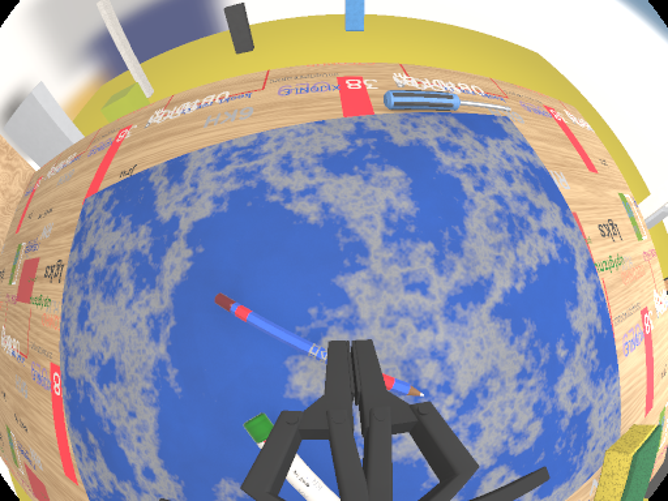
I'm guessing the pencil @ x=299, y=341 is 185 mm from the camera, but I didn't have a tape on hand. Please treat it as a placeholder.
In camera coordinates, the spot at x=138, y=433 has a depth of 97 mm.
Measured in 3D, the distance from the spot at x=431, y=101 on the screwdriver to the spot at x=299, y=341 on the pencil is 217 mm.
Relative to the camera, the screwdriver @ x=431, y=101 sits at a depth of 184 mm.
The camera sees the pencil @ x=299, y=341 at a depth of 119 mm.
